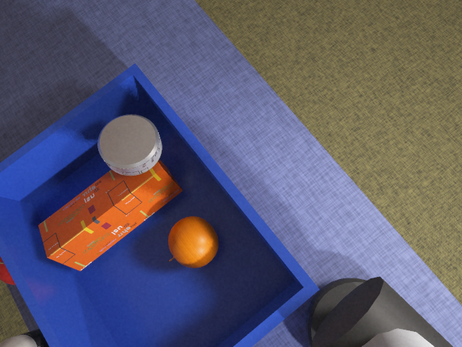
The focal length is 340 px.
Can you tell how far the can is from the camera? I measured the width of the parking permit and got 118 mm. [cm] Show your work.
True size ≈ 8.2 cm
Opposite edges: (100, 154), (159, 135)
Size in the image = √((159 - 100)² + (154 - 135)²) = 62 px
Distance = focal length · true size / size in the image = 340 · 8.2 / 62 = 45.0 cm
